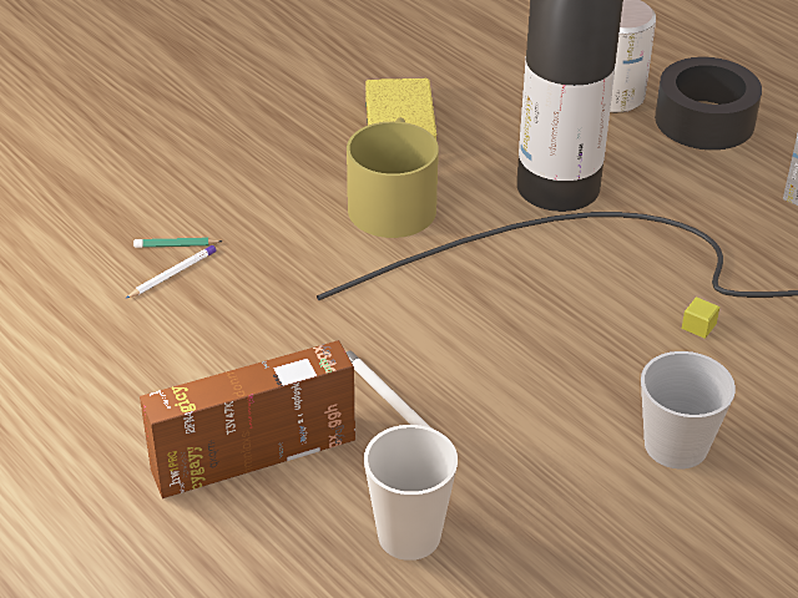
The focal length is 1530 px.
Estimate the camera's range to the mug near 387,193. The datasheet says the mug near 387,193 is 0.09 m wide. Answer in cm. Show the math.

Real size = 9.0 cm (given)
Opposite edges: (347, 177), (437, 177)
Apparent size = 437 − 347 = 90 px
Depth = focal length × real size / apparent size = 1530 × 9.0 / 90 = 153.0 cm
